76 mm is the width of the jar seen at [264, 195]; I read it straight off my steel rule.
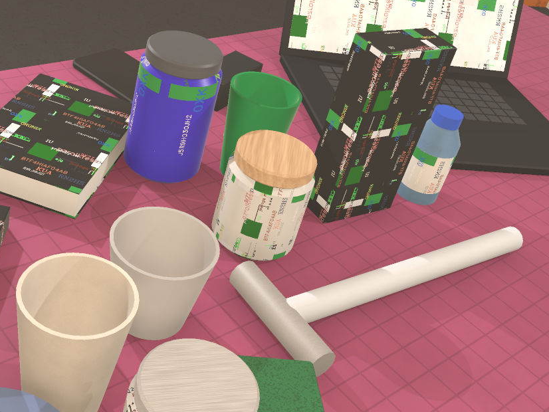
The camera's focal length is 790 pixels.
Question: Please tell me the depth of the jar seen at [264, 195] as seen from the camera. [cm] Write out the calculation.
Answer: Real size = 7.6 cm (from the question)
Opposite edges: (223, 182), (305, 209)
Size in the image = sqrt((305 - 223)^2 + (209 - 182)^2) = 86 px
Depth = focal length * real size / size in the image = 790 * 7.6 / 86 = 69.8 cm
